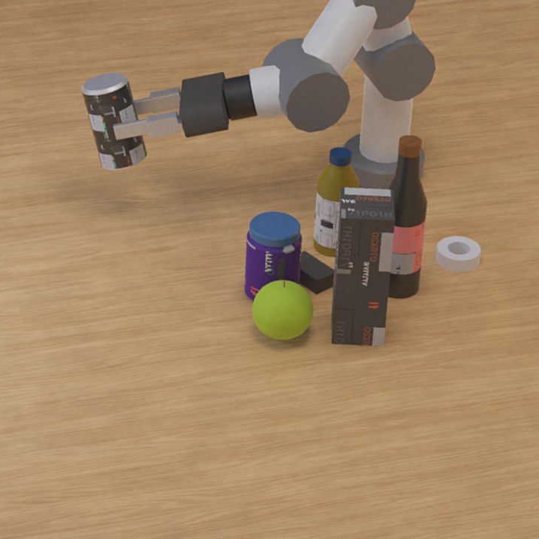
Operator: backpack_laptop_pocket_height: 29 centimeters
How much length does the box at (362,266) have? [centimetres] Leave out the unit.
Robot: 21
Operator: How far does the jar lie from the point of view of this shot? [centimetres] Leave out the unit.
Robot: 296
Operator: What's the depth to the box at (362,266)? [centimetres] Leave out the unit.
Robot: 288
